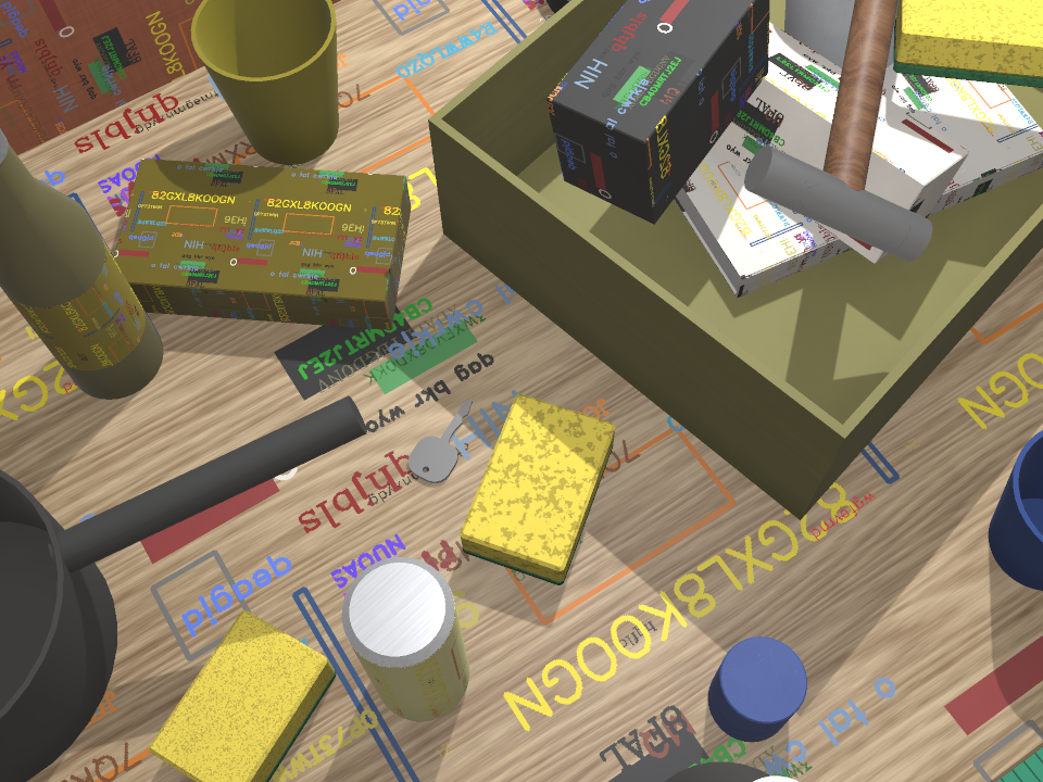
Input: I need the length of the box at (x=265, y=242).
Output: 181 mm
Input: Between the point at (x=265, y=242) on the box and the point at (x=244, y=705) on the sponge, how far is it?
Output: 291 mm
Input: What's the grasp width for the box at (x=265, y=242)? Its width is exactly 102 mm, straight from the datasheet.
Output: 102 mm
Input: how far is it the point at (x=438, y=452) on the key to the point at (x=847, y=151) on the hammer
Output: 297 mm
